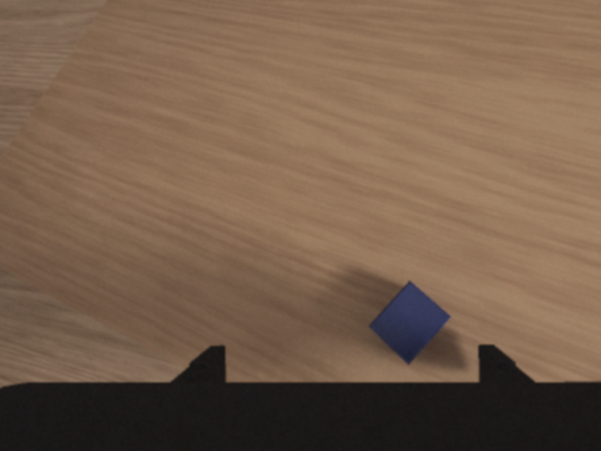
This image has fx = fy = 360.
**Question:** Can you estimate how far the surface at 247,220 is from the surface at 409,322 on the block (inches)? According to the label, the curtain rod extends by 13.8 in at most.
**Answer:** 4.4 in

